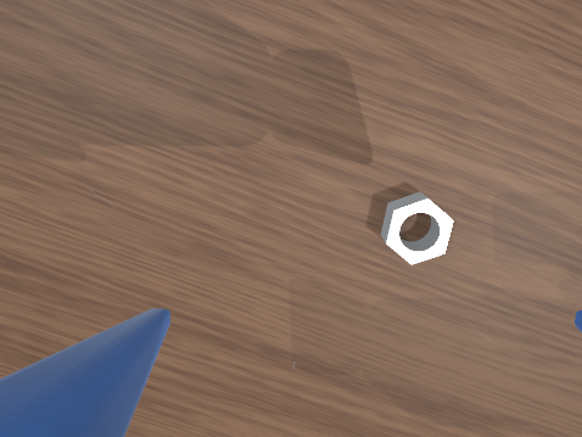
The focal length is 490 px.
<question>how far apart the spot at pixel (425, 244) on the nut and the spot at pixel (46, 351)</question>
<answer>0.183 m.</answer>
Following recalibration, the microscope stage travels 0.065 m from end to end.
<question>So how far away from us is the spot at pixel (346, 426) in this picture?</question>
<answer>0.246 m.</answer>
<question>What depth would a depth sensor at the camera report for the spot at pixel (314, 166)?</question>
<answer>0.212 m.</answer>
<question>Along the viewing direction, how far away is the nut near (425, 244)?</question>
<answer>0.213 m.</answer>
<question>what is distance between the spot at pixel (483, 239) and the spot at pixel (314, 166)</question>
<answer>0.083 m.</answer>
